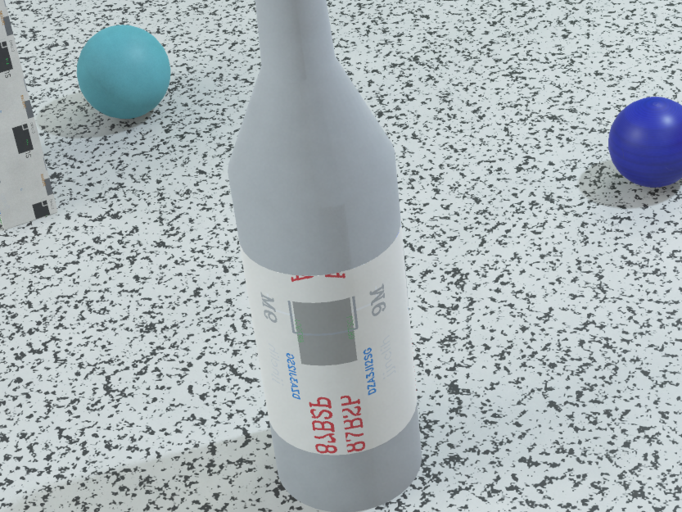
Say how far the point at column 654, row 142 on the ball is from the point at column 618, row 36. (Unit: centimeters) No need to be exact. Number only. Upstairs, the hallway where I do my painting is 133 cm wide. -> 22
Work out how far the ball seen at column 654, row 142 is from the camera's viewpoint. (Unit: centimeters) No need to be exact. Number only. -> 93
